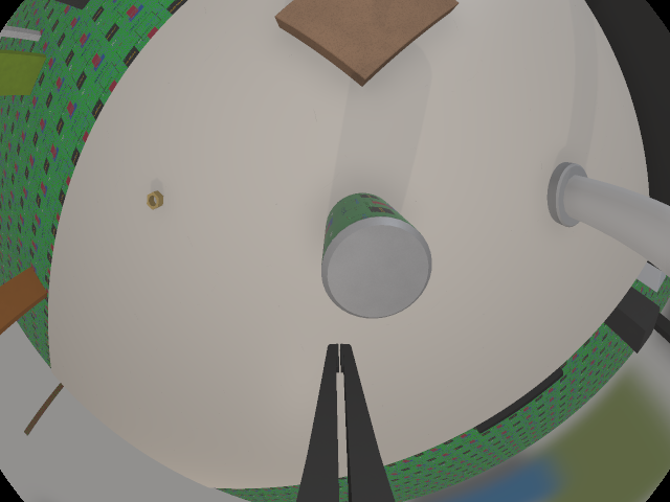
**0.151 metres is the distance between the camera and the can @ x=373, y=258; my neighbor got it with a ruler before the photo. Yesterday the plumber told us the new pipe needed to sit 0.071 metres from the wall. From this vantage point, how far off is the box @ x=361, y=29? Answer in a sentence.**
That's 0.161 metres.

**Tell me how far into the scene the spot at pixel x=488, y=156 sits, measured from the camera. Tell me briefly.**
Depth: 0.227 metres.

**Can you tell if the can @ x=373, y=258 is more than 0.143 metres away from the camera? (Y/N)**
Y

